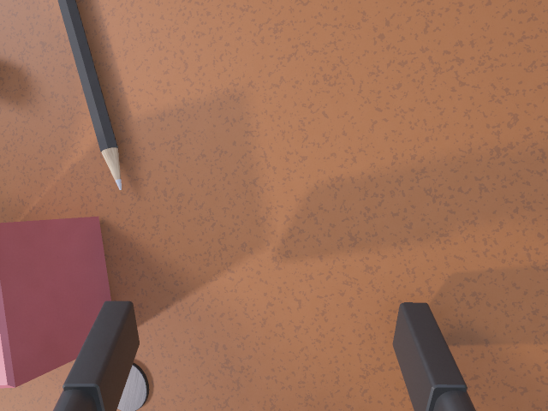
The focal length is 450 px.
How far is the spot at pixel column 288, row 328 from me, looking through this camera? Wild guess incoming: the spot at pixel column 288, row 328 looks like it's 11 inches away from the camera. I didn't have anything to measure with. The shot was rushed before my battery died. ~6.8 inches
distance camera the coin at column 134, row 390 ~7.6 inches
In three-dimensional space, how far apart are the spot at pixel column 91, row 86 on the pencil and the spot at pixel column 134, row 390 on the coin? ~5.1 inches
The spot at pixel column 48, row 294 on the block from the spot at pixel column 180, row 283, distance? ~1.9 inches
